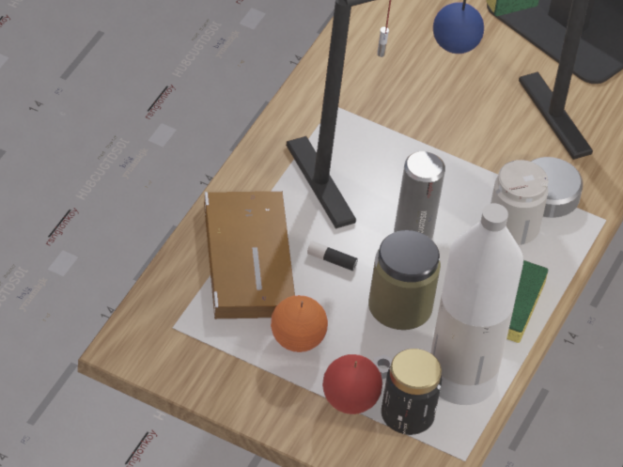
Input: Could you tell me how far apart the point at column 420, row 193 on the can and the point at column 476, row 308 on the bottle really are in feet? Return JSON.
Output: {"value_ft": 0.9}
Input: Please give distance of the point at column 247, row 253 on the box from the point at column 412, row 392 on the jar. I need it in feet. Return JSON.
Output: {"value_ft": 1.1}
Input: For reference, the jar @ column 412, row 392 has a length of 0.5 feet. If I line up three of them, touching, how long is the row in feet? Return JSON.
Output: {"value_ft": 1.5}
